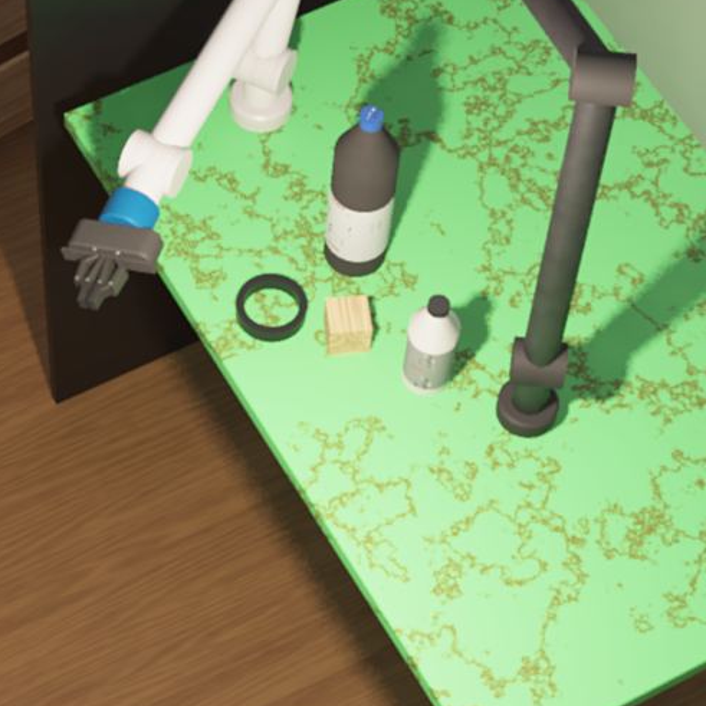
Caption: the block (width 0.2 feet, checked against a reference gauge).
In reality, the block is 0.2 feet wide.
